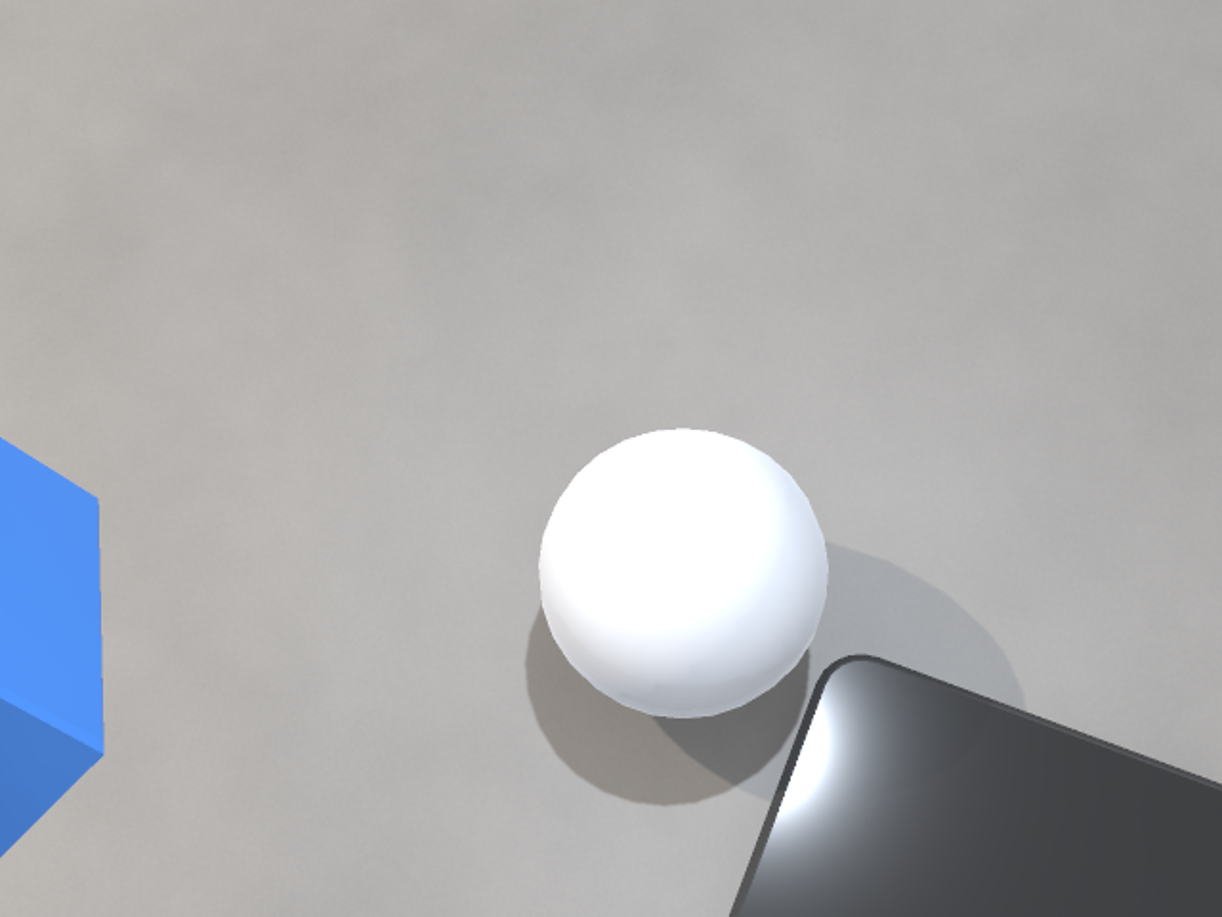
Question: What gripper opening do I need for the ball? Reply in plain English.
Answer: Looks like 2.2 in.

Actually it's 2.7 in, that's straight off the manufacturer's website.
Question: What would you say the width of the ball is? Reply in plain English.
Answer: Based on your figure, 2.7 in.

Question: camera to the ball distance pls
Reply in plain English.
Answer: 17.2 in.

